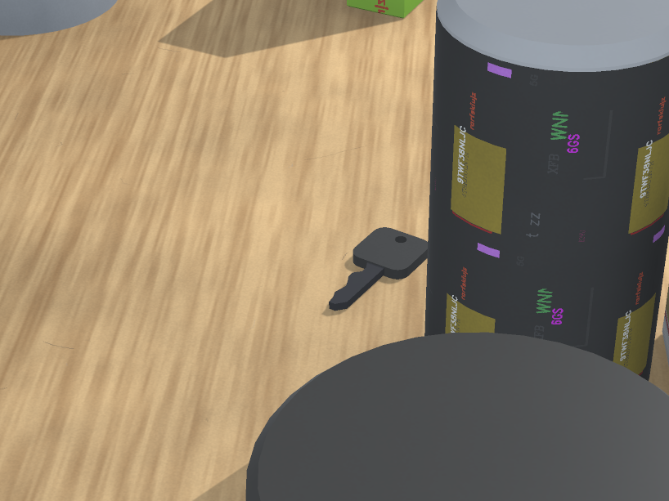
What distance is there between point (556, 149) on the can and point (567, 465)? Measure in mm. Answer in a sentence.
It's about 149 millimetres.

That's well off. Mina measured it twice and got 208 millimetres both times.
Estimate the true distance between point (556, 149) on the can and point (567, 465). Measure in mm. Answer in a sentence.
It comes to 208 millimetres.

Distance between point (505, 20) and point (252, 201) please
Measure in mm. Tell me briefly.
250 millimetres

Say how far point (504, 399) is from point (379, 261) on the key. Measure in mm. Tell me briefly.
Straight line: 342 millimetres.

